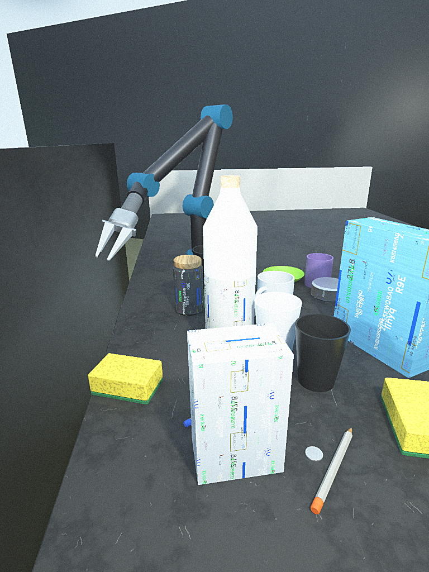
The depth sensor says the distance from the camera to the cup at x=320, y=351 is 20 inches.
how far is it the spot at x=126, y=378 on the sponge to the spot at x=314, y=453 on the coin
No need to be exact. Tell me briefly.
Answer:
I get 11 inches.
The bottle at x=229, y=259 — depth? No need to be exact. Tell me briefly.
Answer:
22 inches.
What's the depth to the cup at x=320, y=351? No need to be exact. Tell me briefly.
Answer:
Depth: 20 inches.
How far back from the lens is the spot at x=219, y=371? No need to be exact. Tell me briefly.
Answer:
The camera is 14 inches from the spot at x=219, y=371.
